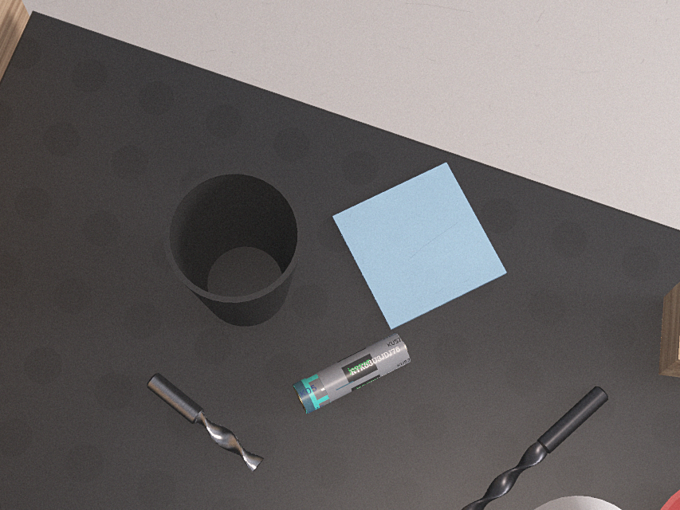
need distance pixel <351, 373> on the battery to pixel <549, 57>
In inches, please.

~42.9 in

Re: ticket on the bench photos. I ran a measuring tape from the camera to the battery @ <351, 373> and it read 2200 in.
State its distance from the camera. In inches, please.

I think there's been a mix-up: it looks like 29.7 in, not 2200 in.

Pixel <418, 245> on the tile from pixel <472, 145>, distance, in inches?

~37.7 in

